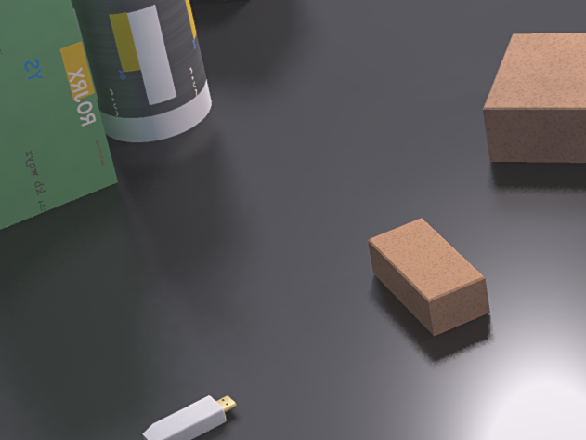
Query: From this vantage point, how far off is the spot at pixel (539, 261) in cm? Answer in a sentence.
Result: The spot at pixel (539, 261) has a depth from the camera of 89 cm.
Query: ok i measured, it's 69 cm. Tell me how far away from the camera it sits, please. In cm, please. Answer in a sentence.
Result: The camera sees the spot at pixel (539, 261) at a depth of 69 cm.
